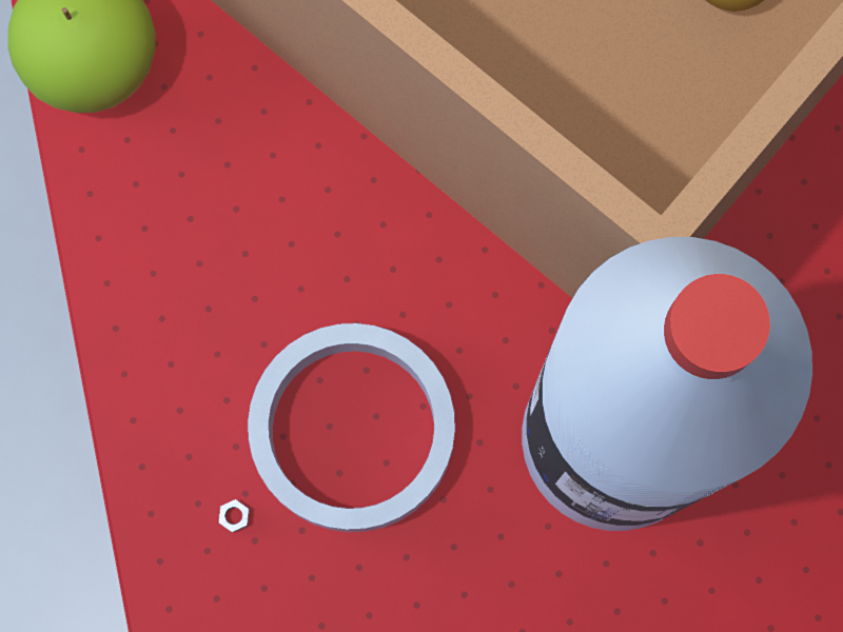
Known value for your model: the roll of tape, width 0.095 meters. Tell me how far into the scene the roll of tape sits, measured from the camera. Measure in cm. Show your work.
True size = 9.5 cm (given)
Opposite edges: (278, 354), (425, 500)
Apparent size = √((425 - 278)² + (500 - 354)²) = 207 px
Focal length ≈ 1820 px
Depth = focal length · true size / apparent size = 1820 · 9.5 / 207 = 83.5 cm
